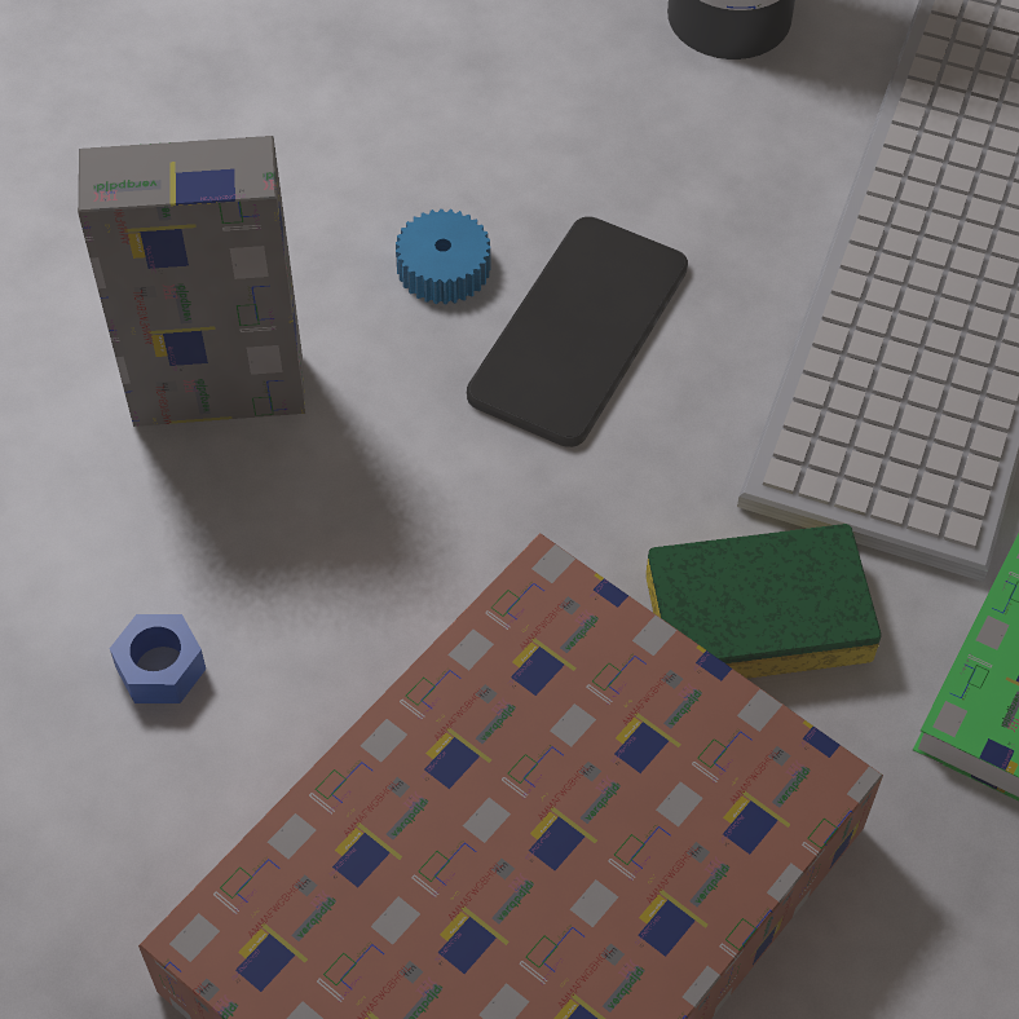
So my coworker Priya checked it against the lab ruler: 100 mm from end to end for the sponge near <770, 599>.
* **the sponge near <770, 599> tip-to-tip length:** 100 mm
